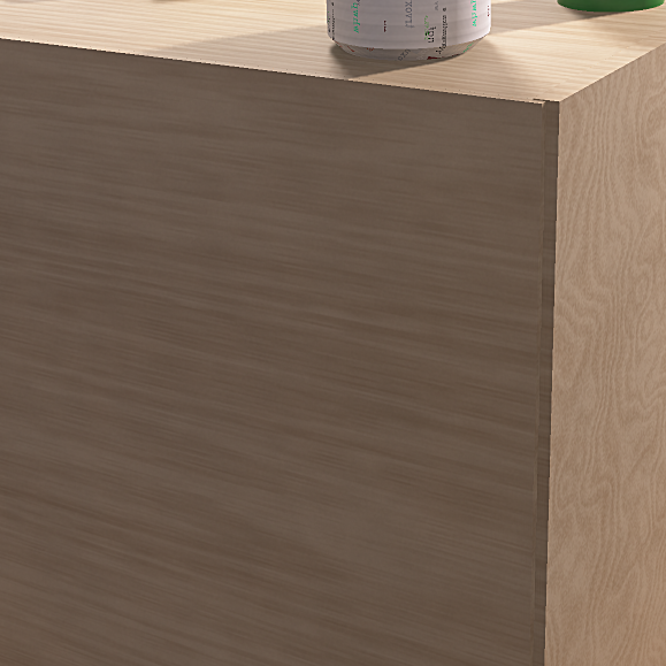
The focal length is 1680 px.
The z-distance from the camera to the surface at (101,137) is 28.3 inches.
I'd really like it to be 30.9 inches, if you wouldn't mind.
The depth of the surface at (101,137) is 28.3 inches.
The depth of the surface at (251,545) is 29.7 inches.
